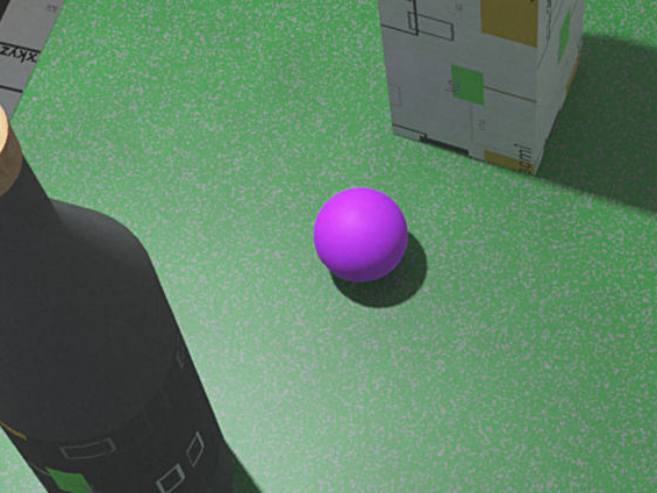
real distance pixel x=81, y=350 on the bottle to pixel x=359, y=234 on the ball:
8.6 inches.
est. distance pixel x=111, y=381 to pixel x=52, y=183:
10.6 inches.
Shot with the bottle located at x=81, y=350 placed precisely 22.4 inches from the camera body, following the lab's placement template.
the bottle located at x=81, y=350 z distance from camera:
22.4 inches.
